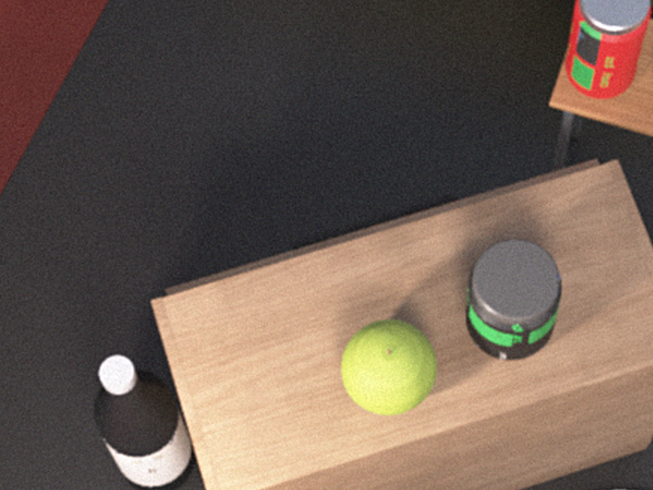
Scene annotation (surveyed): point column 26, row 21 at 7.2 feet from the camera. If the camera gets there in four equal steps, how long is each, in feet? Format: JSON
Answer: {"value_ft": 1.8}
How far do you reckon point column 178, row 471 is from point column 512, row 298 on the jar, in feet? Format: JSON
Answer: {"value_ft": 1.2}
